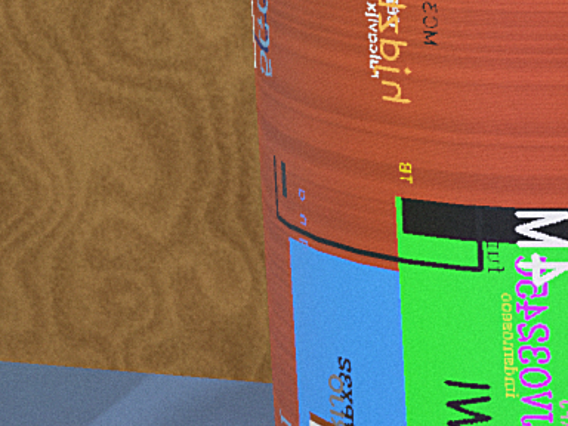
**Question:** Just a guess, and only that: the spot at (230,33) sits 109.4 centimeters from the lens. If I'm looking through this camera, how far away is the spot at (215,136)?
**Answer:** 94.6 centimeters

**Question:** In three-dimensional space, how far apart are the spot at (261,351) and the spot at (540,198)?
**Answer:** 46.1 centimeters

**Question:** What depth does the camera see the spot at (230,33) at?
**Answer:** 93.8 centimeters

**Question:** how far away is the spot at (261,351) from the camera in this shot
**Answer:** 95.6 centimeters

